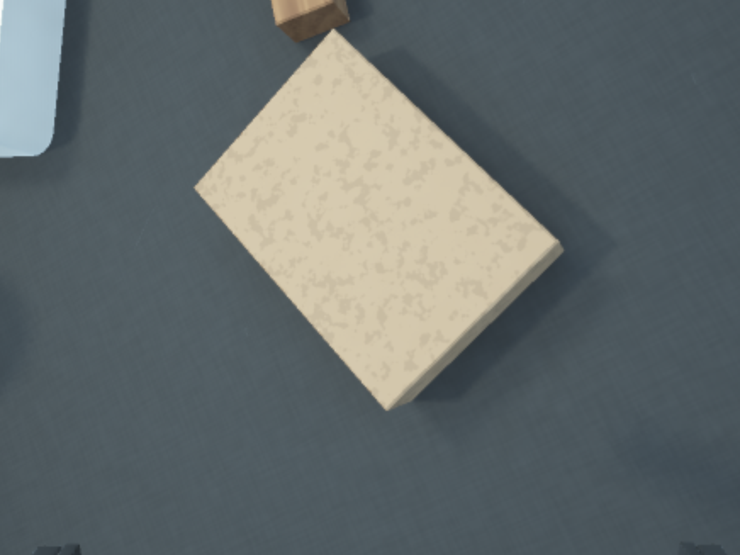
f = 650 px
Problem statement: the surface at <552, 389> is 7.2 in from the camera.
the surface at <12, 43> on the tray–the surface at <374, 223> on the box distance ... 6.1 in
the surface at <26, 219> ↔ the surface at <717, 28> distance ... 9.6 in
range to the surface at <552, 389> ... 7.2 in
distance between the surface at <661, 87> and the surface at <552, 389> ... 3.5 in
